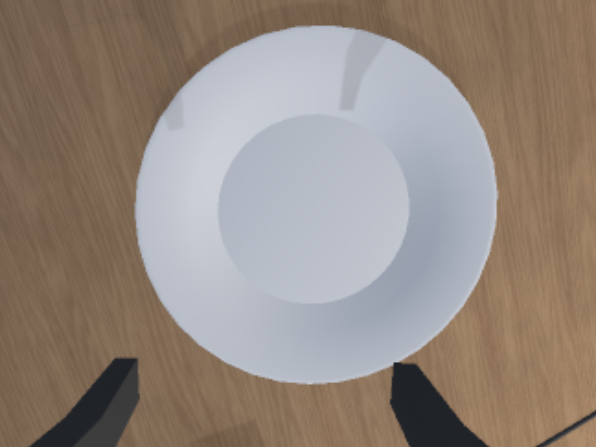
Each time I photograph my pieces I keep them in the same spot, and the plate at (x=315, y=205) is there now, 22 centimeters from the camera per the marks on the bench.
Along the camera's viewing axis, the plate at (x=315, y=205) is 22 centimeters out.
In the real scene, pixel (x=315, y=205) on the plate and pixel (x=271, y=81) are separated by 7.2 centimeters, point to point.
